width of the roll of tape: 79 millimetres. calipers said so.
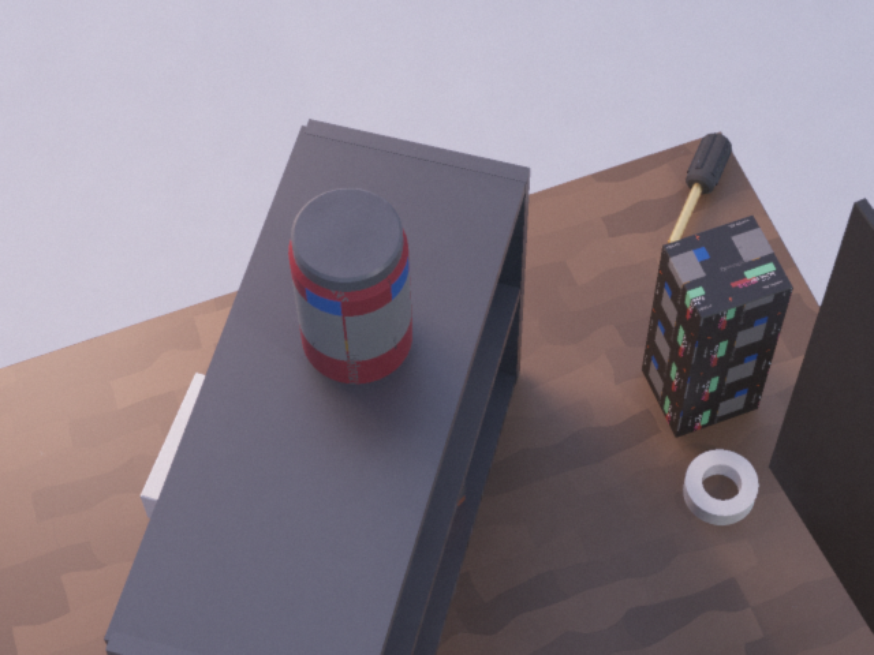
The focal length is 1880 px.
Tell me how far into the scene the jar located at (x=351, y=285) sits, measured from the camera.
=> 1565 millimetres.
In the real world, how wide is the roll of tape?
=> 79 millimetres wide.
